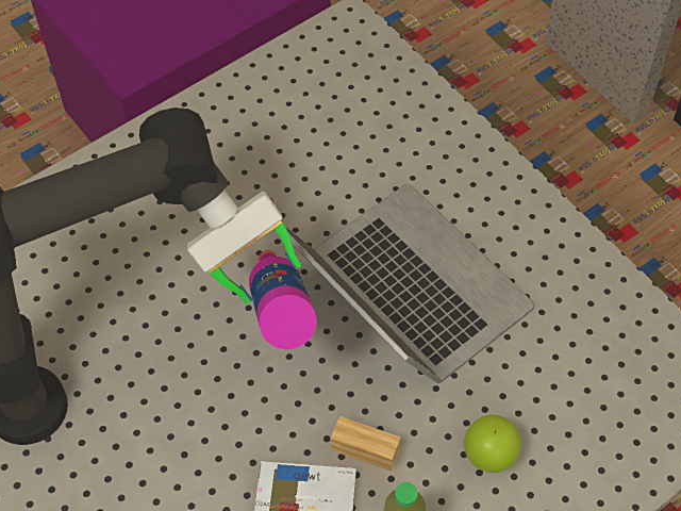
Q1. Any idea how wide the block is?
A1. About 0.05 m.

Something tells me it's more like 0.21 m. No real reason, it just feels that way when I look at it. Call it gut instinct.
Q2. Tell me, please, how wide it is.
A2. About 0.05 m.

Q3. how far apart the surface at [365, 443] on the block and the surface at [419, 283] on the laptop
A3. About 0.3 m.

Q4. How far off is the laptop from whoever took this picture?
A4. About 2.08 m.

